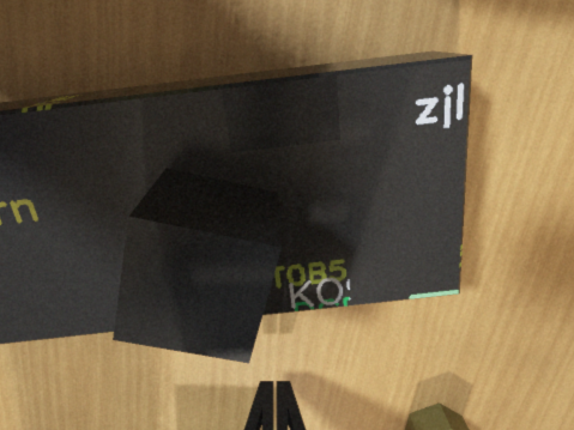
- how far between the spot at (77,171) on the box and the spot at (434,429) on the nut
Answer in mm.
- 134 mm
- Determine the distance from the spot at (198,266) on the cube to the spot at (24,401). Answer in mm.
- 117 mm
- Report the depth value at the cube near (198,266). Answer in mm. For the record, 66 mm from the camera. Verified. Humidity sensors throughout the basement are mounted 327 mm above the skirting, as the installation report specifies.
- 66 mm
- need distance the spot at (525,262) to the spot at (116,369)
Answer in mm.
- 132 mm
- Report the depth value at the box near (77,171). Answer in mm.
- 83 mm
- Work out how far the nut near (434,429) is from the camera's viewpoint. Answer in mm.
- 139 mm
